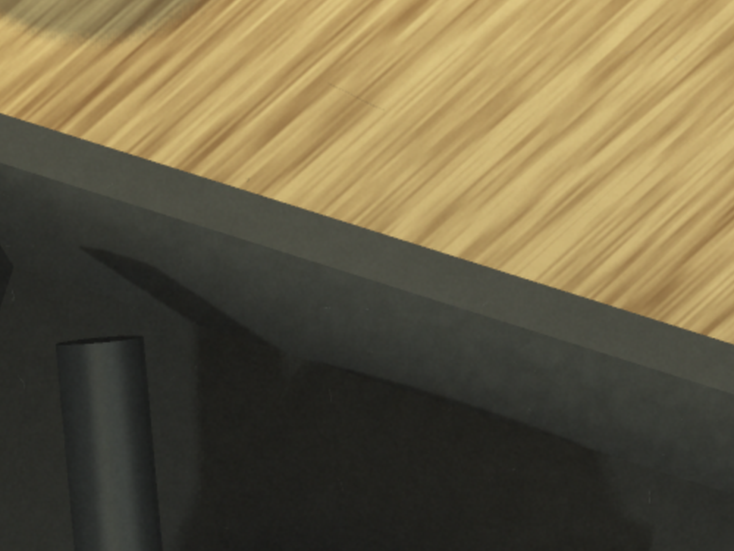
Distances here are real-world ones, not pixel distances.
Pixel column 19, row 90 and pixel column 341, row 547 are 0.153m apart.
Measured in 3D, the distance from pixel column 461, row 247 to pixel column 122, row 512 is 0.169m.
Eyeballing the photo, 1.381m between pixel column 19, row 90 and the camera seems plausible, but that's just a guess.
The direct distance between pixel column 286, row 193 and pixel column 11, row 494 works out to 0.111m.
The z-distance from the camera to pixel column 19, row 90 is 1.433m.
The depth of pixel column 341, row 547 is 1.412m.
